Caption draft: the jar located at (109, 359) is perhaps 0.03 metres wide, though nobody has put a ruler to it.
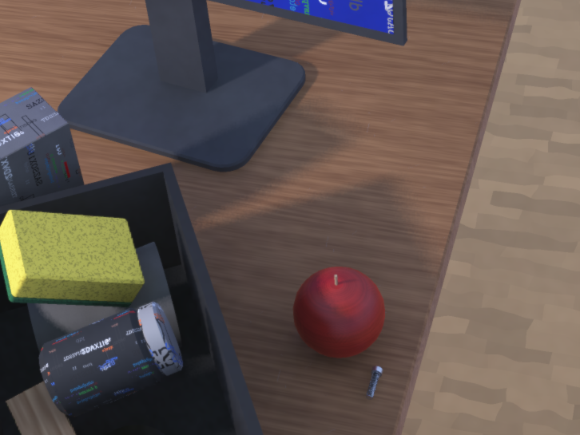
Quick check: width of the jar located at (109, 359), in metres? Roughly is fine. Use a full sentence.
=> The span of the jar located at (109, 359) from edge to edge is 0.06 metres.
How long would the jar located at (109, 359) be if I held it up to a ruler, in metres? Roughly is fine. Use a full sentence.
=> The span of the jar located at (109, 359) along its longest direction is 0.1 metres.
